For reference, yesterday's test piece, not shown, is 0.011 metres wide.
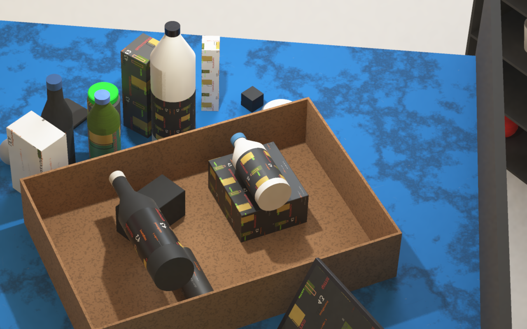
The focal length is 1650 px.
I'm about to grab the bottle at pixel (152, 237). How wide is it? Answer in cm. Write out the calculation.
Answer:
Depth ≈ 297.8 cm
Edge pixels: (129, 240), (165, 218)
Size in the image = √((165 - 129)² + (240 - 218)²) = 42 px
True size = depth · size in the image / focal length = 297.8 · 42 / 1650 = 7.6 cm
